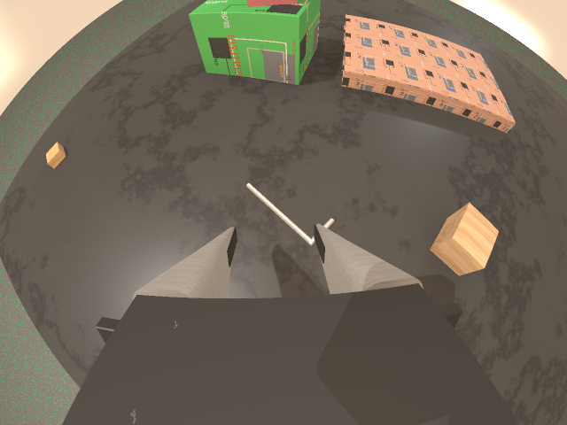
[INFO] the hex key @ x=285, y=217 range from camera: 7.6 inches
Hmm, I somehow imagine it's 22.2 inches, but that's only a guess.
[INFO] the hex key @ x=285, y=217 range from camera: 7.6 inches
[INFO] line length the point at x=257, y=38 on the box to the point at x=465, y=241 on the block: 9.9 inches
